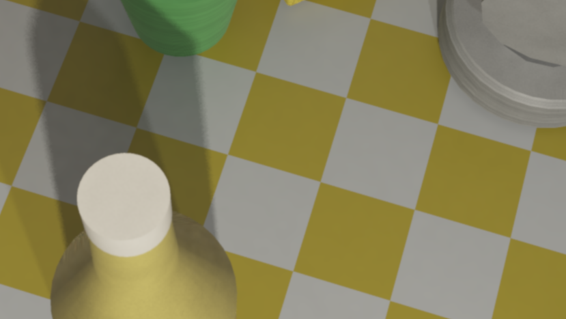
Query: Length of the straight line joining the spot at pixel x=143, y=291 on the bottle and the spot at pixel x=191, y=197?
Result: Around 10.8in
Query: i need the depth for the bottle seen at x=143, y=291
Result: Around 17.6in
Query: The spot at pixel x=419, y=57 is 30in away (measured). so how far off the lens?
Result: 30in
